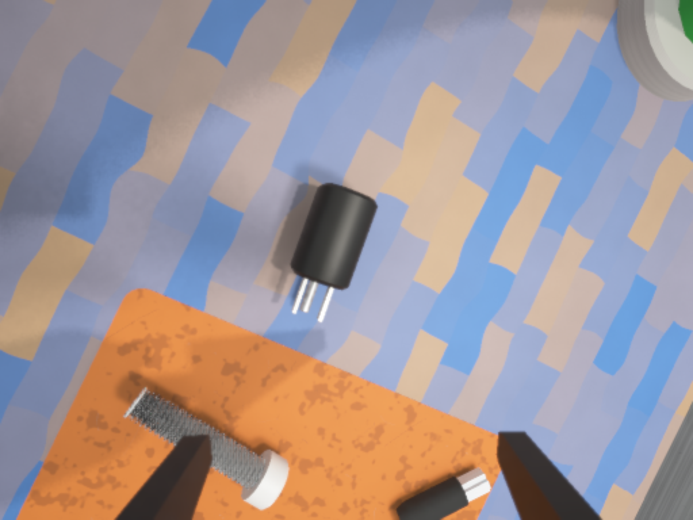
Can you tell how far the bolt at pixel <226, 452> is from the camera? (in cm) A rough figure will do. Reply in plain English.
I'd say 20 centimetres.
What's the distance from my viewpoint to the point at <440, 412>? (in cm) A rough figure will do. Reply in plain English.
24 centimetres or so.
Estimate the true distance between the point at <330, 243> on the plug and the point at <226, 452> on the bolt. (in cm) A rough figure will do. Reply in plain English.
Around 11 centimetres.
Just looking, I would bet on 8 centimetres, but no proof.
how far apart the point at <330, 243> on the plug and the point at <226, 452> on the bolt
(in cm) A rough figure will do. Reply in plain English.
Around 11 centimetres.
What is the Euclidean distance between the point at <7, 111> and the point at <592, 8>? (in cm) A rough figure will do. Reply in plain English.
I'd say 30 centimetres.
